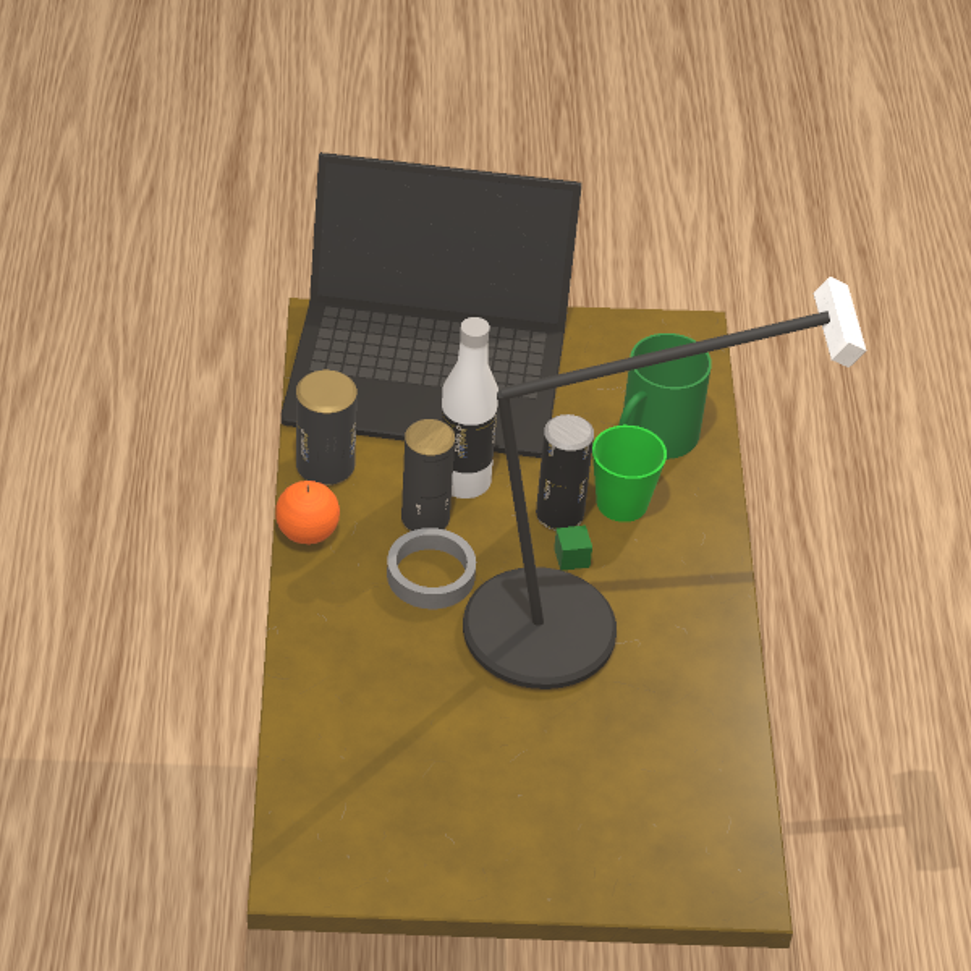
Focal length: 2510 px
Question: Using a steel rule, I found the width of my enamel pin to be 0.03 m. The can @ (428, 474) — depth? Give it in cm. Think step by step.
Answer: Physical size ≈ 5.2 cm
Edge pixels: (403, 473), (451, 476)
Apparent size = sqrt((451 - 403)^2 + (476 - 473)^2) = 48 px
Depth = focal length * physical size / apparent size = 2510 * 5.2 / 48 = 271.9 cm
